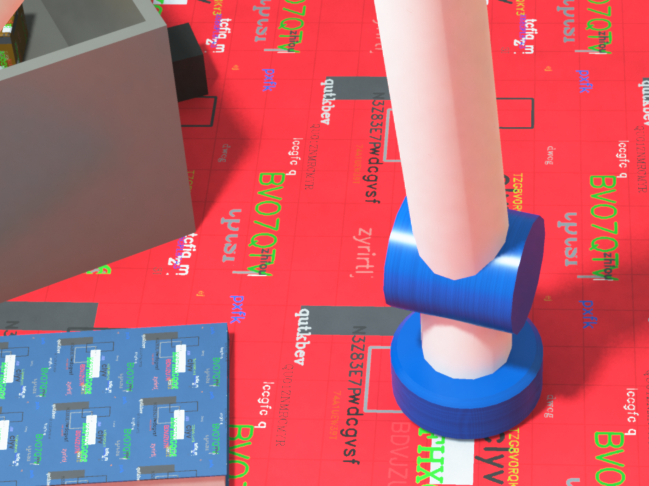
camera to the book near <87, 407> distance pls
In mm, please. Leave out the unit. 1259
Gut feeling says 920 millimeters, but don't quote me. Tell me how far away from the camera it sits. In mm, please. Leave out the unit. 1259
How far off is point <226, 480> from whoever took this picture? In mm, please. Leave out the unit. 1234
